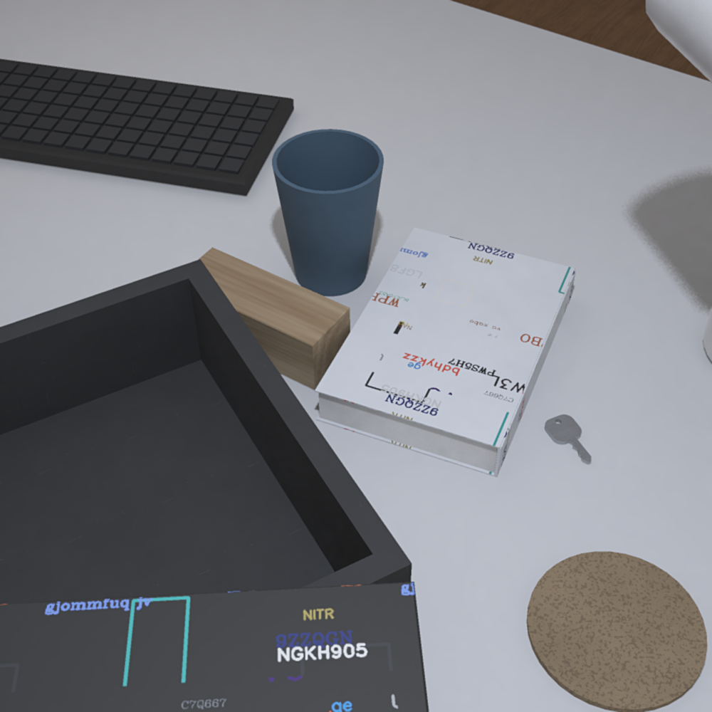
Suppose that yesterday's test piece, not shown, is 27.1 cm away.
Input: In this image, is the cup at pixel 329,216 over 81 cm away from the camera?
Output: No
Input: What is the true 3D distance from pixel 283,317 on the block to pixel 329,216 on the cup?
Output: 7.4 cm
